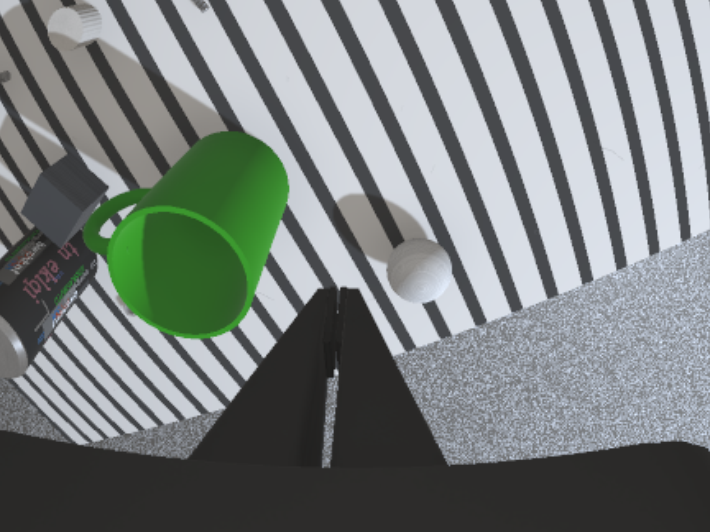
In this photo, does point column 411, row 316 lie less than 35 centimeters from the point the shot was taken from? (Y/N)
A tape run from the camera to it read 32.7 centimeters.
Y
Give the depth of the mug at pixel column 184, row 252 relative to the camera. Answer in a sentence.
That's 26.2 centimeters.
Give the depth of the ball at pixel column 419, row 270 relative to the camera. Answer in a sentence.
It's 26.7 centimeters away.
